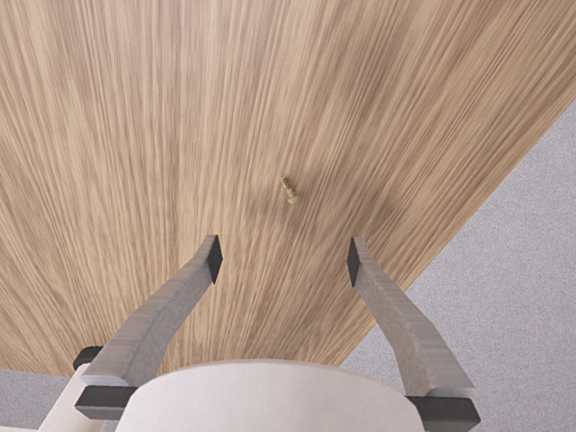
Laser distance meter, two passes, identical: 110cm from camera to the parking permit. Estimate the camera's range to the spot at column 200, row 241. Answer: It's 24.7cm away.
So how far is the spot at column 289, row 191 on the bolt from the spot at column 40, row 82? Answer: roughly 18.1cm
